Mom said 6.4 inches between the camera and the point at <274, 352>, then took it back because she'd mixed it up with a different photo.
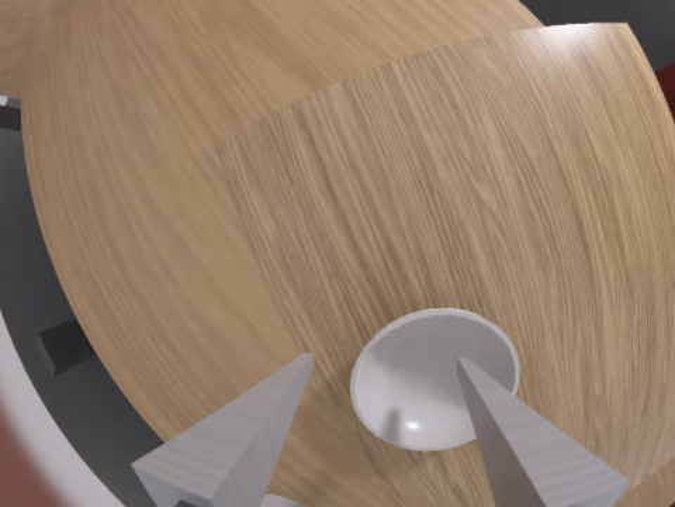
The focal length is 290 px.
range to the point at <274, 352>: 8.5 inches
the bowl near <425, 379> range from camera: 7.5 inches
